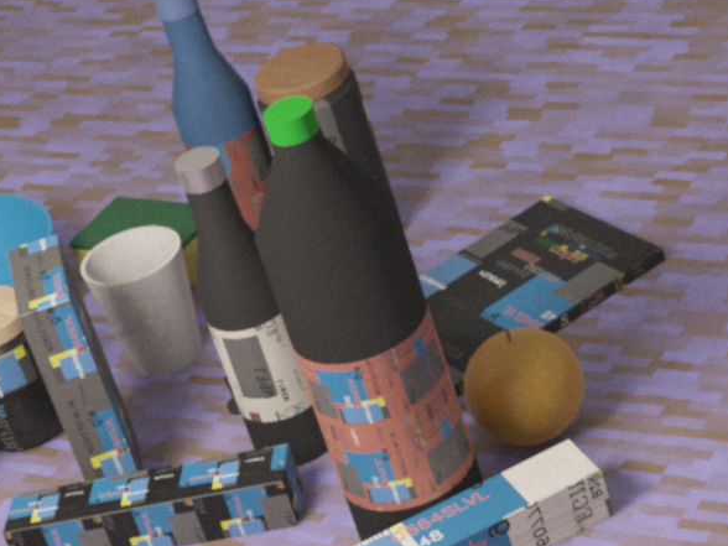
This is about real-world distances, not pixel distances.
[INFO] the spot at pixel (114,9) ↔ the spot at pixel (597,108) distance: 0.58 meters
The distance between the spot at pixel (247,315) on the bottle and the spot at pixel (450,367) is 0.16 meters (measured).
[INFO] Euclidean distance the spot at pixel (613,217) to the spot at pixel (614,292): 0.1 meters
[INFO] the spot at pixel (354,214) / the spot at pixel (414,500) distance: 0.19 meters
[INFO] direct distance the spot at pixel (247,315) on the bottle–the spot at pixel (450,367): 0.16 meters
